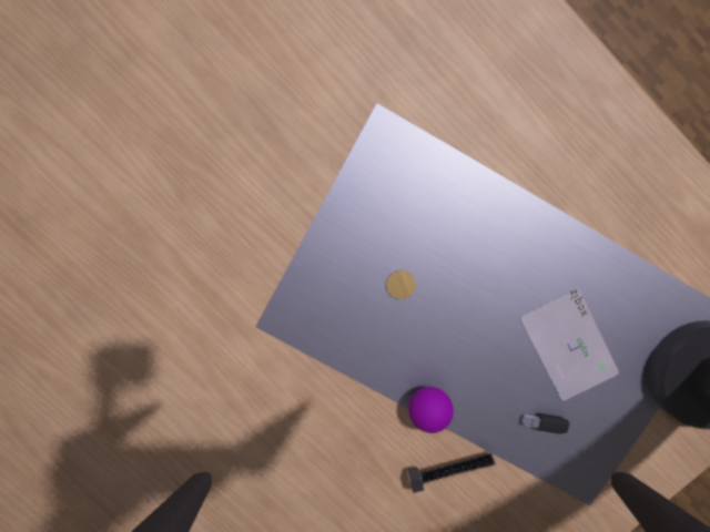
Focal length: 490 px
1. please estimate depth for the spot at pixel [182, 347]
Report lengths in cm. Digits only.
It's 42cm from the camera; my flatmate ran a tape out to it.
42
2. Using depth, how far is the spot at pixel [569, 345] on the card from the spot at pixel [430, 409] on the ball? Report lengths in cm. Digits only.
13
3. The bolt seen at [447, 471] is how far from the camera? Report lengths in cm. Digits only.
42
